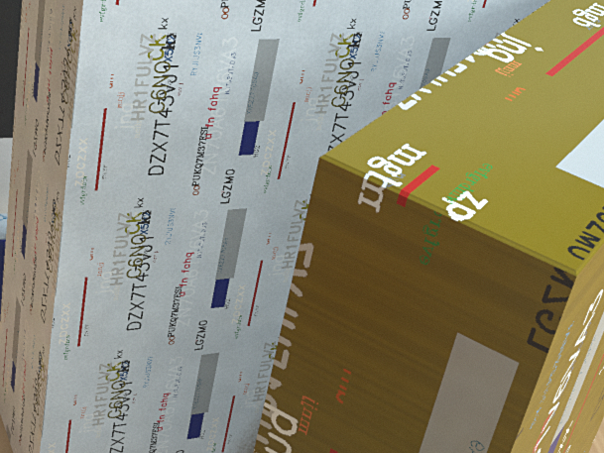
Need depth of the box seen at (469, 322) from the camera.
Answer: ~25.7 cm
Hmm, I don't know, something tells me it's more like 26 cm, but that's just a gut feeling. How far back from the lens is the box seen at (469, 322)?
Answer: ~25.7 cm
